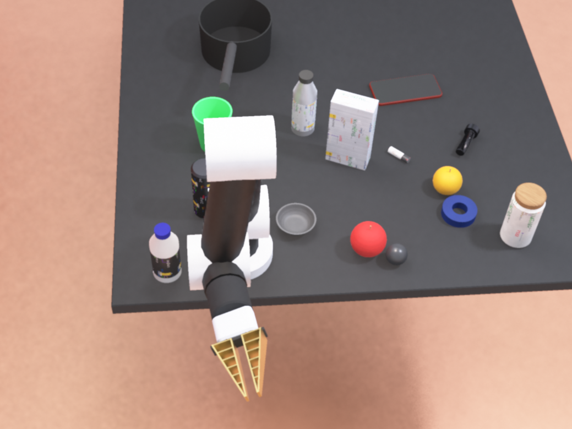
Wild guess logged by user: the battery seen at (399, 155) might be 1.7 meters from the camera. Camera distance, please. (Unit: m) 1.99 meters.
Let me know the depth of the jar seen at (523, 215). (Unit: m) Around 1.77 meters.
